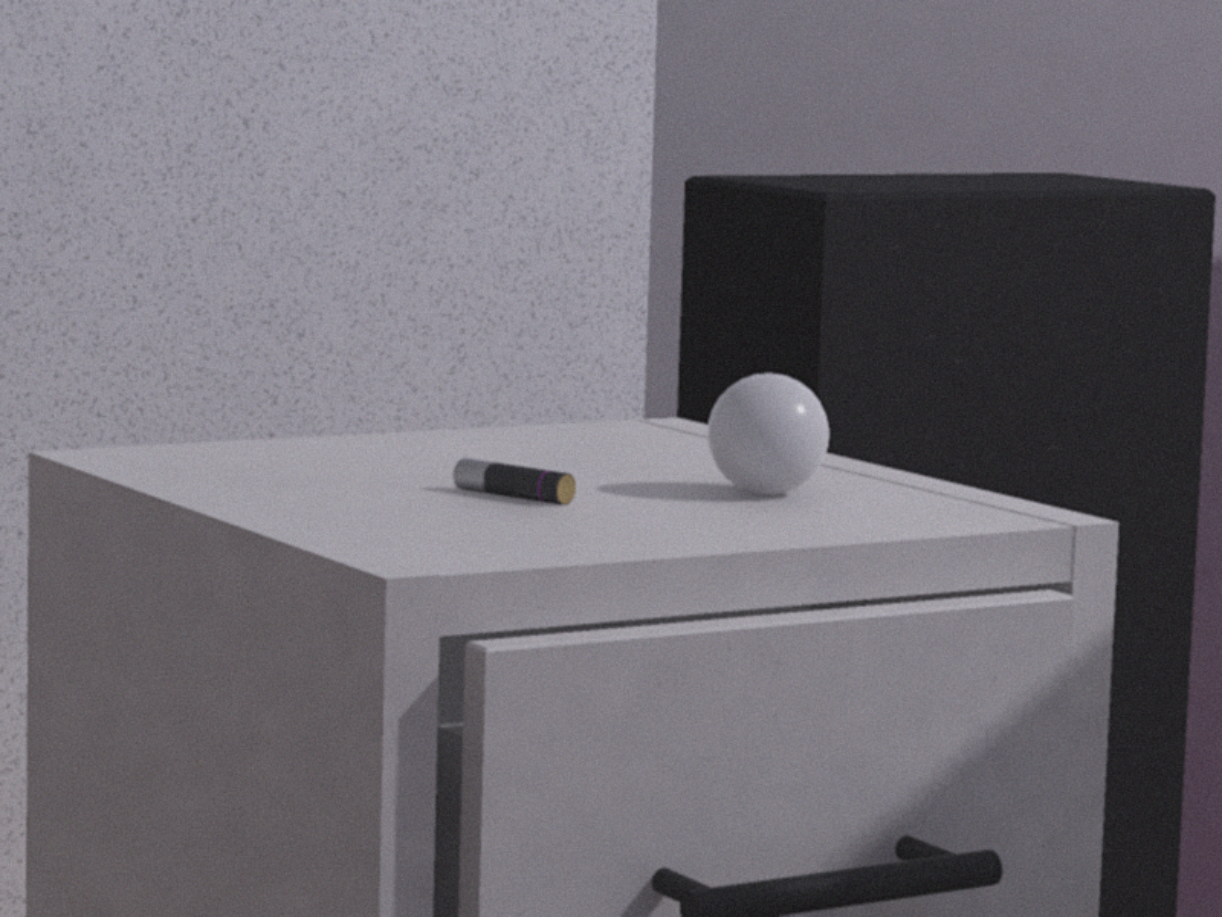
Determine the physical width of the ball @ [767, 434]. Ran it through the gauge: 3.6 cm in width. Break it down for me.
Real size = 3.6 cm, as given
No estimate is needed, so the answer is 3.6 cm.
